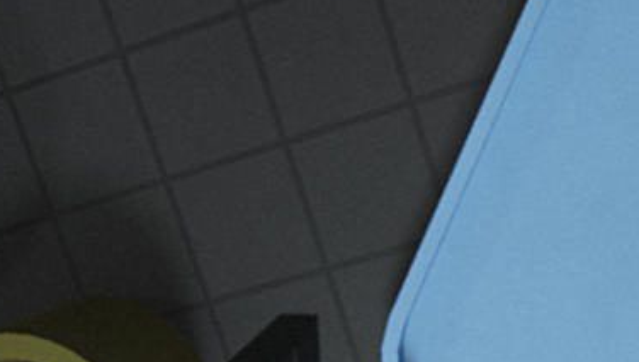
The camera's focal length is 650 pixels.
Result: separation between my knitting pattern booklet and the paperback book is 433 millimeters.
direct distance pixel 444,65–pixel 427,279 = 85 millimeters.
